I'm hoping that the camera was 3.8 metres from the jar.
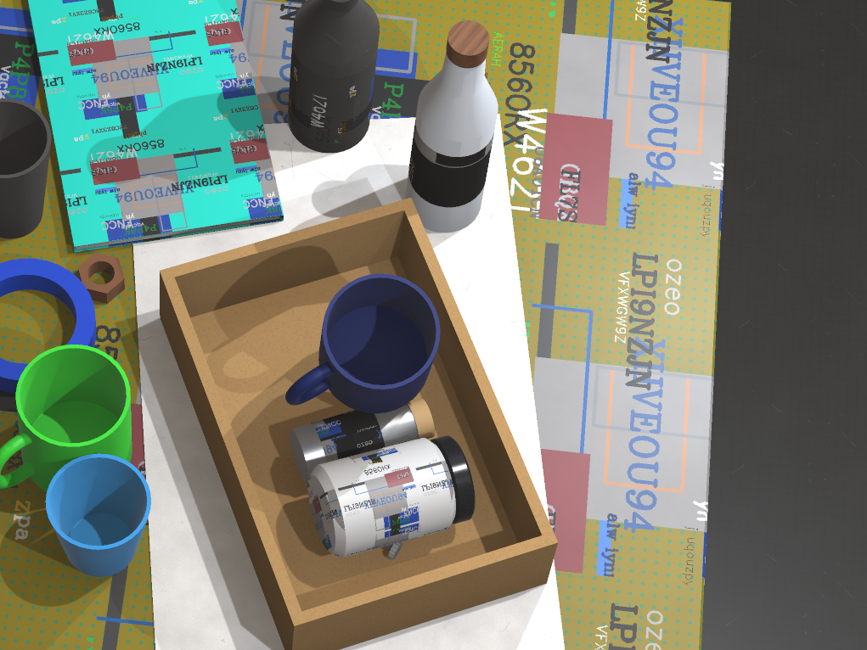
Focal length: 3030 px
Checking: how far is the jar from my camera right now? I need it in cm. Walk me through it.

Actual span ≈ 11.8 cm
Opposite edges: (313, 515), (470, 473)
Span in pixels = √((470 - 313)² + (515 - 473)²) = 163 px
Distance = focal length · actual span / span in pixels = 3030 · 11.8 / 163 = 219.3 cm
